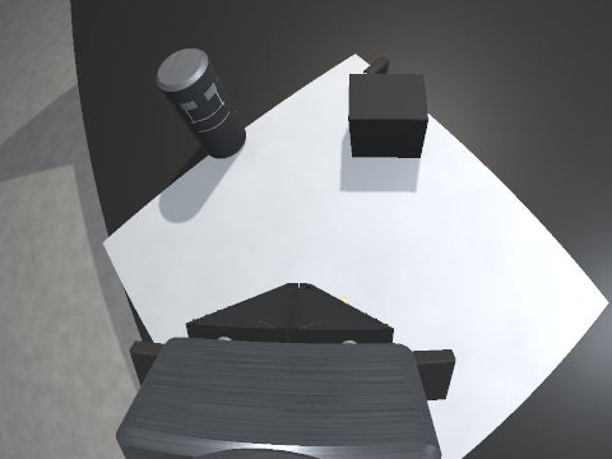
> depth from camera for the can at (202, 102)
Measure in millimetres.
The camera sees the can at (202, 102) at a depth of 340 mm.
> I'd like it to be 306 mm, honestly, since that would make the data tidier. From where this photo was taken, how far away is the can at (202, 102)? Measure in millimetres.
The camera is separated from the can at (202, 102) by 340 mm.
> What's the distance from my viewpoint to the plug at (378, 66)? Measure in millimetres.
The range from the camera to the plug at (378, 66) is 433 mm.
